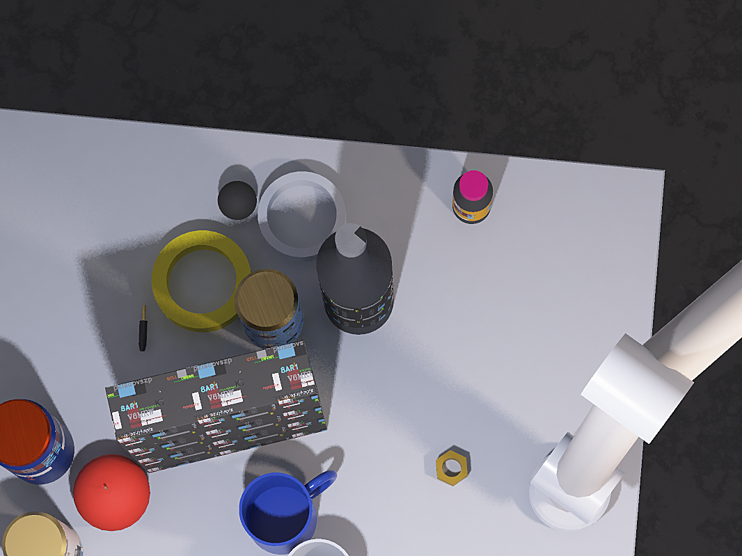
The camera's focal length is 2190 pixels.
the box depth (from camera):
2.1 m
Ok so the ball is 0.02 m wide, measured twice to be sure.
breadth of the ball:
0.02 m
